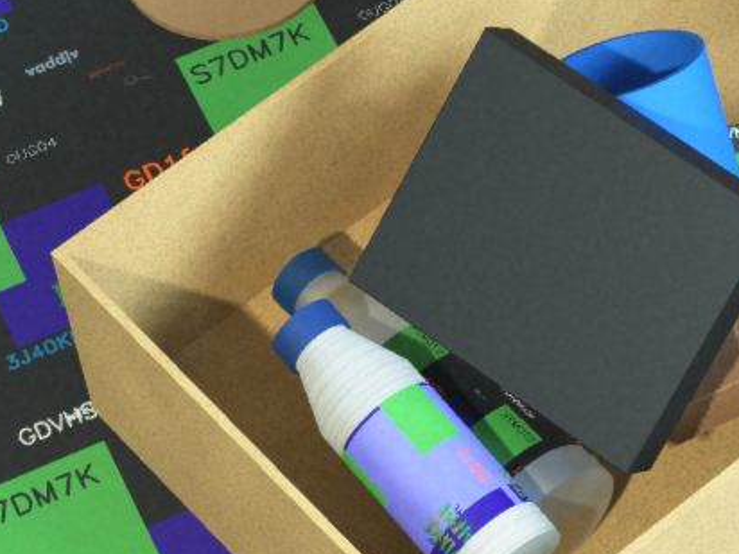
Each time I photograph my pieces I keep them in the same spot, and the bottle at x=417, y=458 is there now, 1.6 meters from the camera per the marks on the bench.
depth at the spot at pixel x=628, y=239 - 1.6 meters
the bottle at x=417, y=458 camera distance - 1.6 meters
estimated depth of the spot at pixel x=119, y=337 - 1.6 meters
